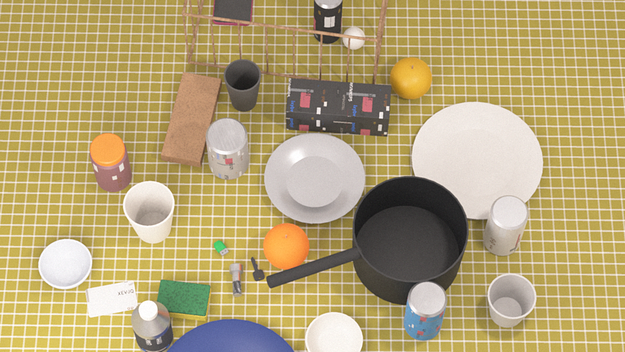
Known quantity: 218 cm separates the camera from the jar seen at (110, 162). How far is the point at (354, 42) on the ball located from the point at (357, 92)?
11 cm.
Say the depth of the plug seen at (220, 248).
222 cm.
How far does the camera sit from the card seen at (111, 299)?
219 cm.
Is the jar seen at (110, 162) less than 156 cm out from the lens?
No.
